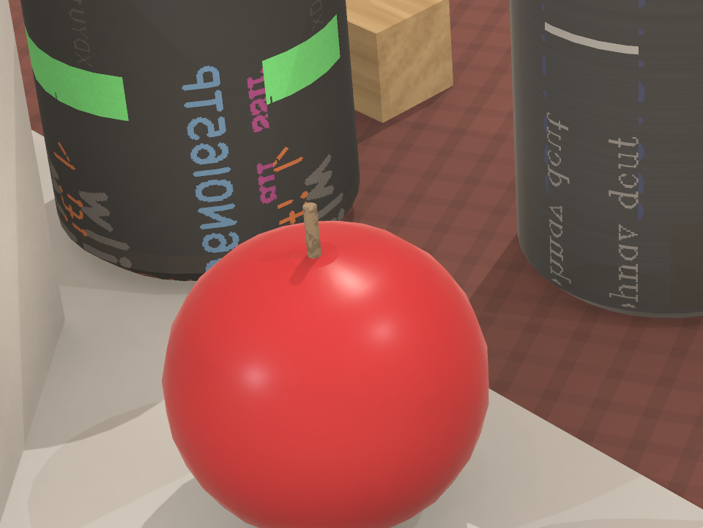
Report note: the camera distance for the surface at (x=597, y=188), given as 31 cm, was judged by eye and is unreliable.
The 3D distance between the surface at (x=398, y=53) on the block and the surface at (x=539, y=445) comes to 13.9 cm.
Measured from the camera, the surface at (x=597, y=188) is 43.9 cm away.
